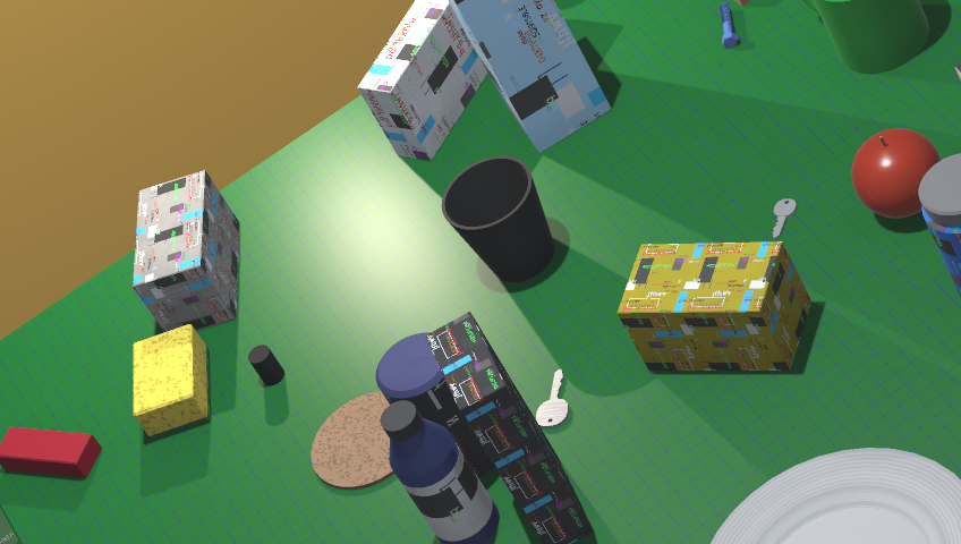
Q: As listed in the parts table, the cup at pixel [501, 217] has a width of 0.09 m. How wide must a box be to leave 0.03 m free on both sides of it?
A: 0.15 m.
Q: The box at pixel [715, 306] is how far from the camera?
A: Around 3.45 m.
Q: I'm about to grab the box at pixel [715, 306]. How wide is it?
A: Around 0.13 m.
